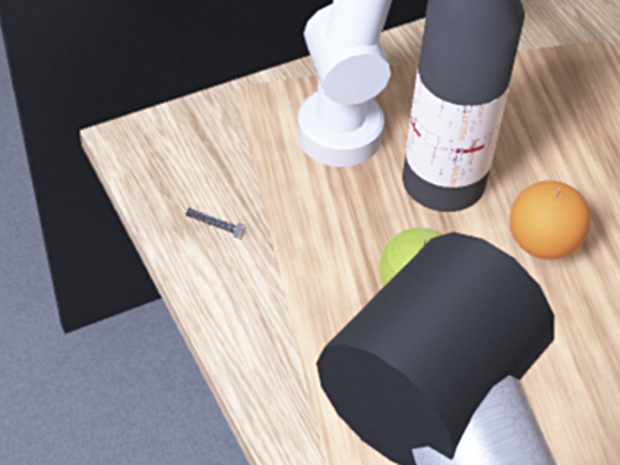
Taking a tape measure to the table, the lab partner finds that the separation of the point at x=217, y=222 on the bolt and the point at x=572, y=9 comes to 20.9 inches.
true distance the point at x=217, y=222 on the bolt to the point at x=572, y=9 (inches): 20.9
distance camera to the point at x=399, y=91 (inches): 56.1
